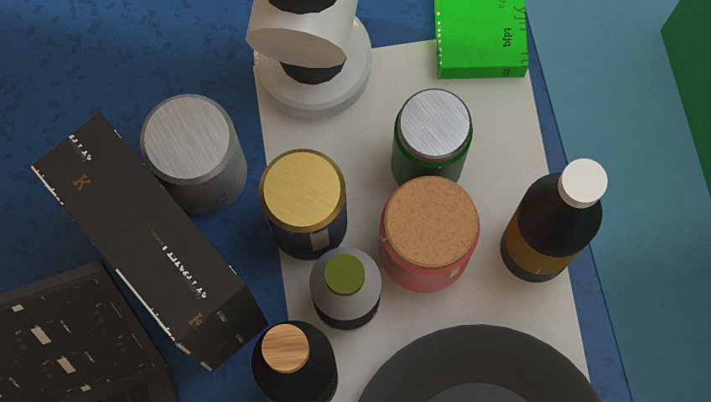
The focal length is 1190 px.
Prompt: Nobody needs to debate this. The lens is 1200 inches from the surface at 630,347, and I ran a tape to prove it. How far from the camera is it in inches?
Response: I think there's been a mix-up: it looks like 67.4 inches, not 1200 inches.

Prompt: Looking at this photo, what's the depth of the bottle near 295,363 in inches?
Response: about 30.1 inches

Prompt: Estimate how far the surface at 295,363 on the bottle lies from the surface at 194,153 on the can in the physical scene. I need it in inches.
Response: about 9 inches

